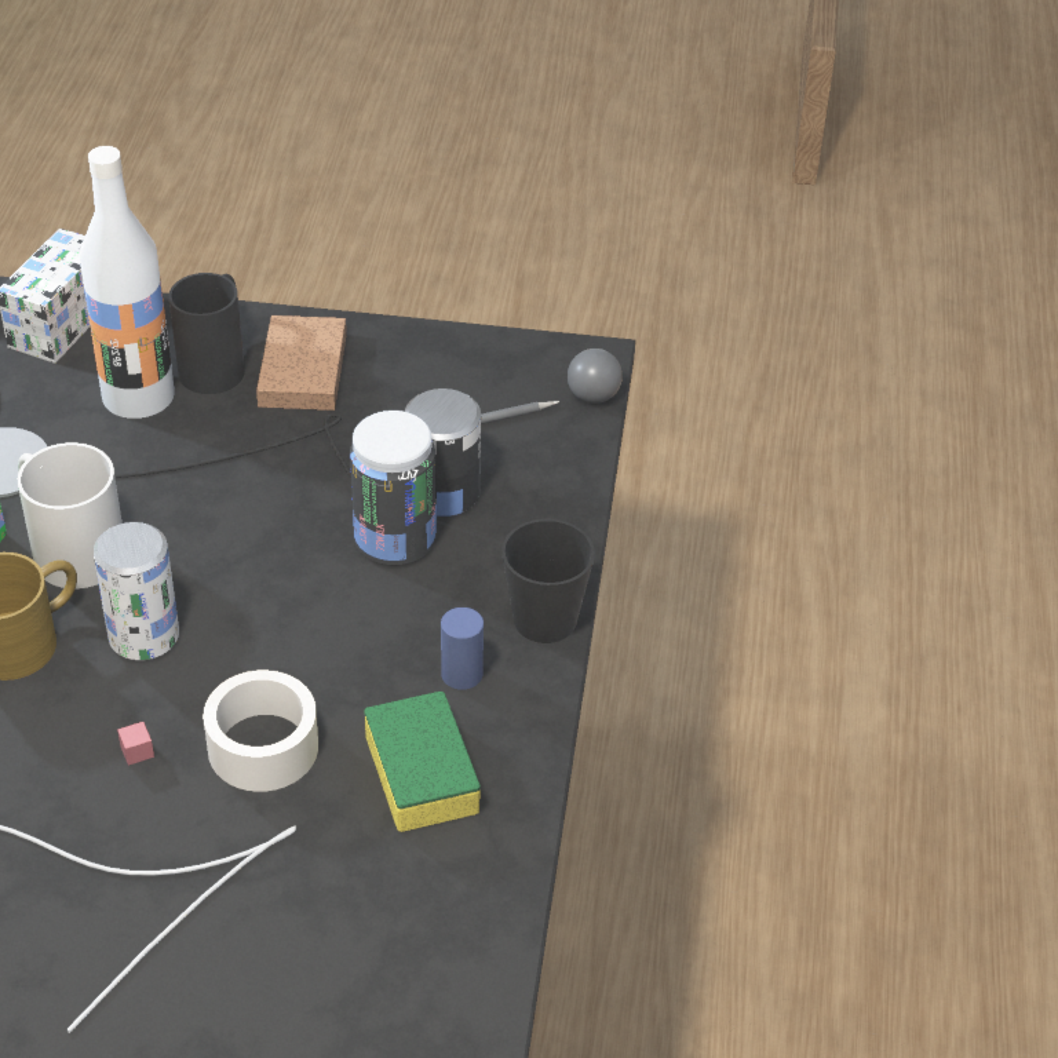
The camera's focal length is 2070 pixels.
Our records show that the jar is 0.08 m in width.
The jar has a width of 0.08 m.
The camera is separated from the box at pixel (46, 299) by 2.24 m.
